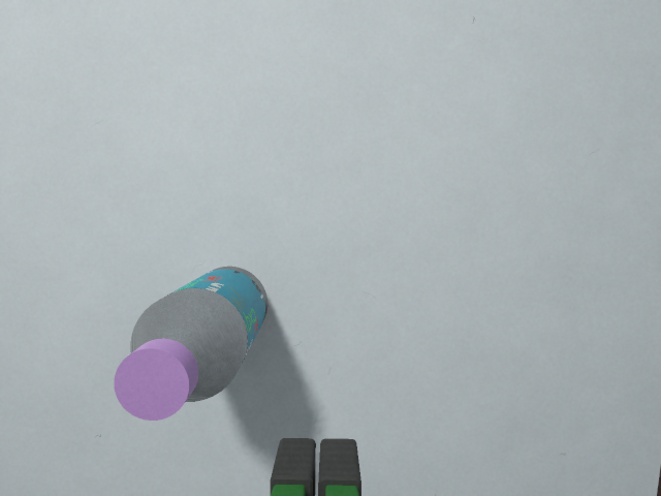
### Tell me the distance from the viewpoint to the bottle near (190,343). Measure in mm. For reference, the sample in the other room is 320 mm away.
188

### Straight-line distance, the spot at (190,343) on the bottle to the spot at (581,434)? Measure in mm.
314

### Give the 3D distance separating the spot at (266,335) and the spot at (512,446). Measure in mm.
211

